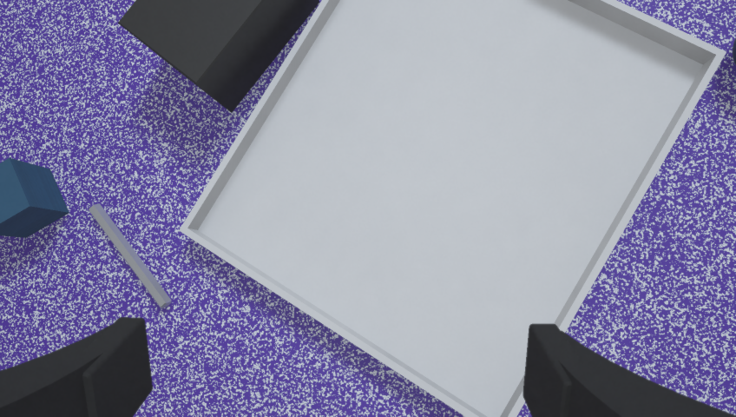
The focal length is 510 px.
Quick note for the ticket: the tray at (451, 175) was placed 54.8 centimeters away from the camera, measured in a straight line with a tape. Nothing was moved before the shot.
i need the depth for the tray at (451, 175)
54.8 centimeters
